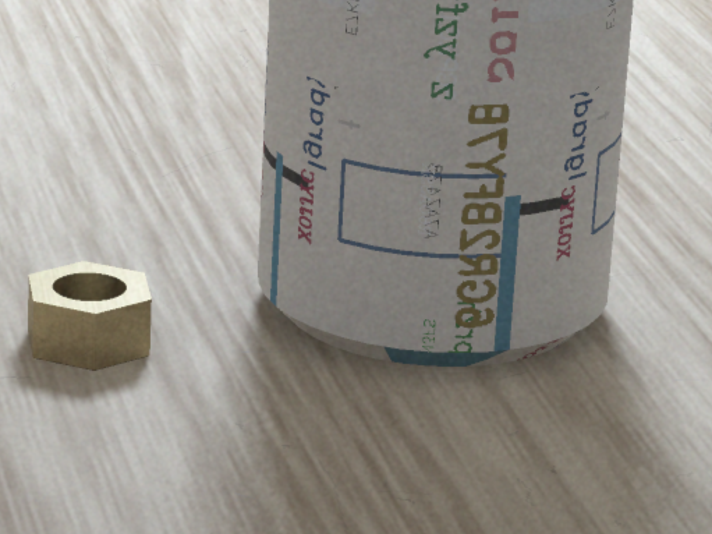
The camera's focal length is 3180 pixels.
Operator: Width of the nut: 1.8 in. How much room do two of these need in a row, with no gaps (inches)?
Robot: That comes to 3.6 in.
